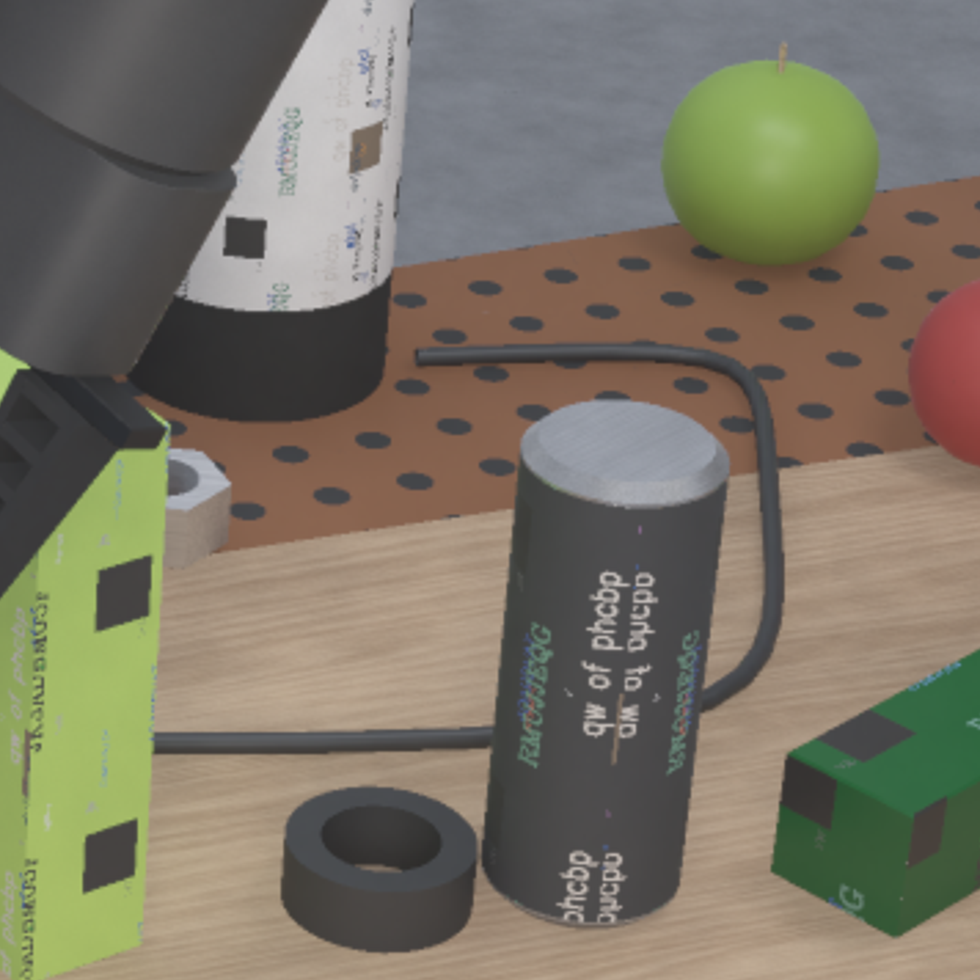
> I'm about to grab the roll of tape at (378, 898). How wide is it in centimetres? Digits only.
5
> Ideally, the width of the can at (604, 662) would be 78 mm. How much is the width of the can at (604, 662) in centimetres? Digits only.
5.2
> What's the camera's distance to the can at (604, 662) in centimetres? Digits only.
112.9
